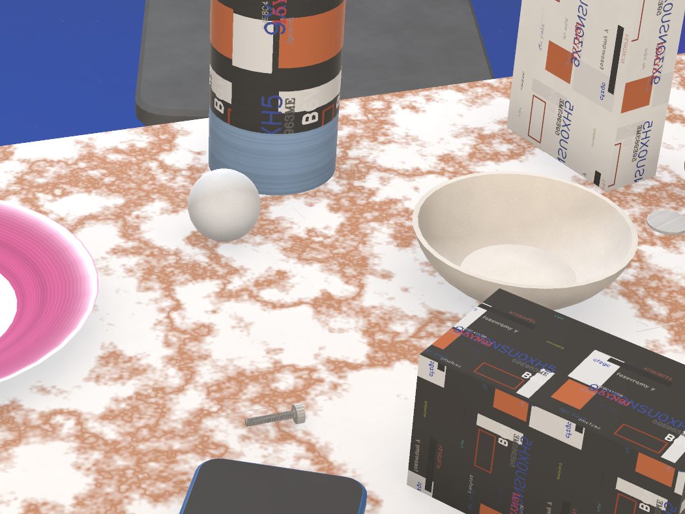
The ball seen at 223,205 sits 886 millimetres from the camera.
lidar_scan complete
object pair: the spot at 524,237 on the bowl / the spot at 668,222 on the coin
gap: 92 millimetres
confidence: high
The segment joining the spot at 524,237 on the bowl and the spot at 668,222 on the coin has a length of 92 millimetres.
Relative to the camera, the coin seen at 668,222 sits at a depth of 948 millimetres.
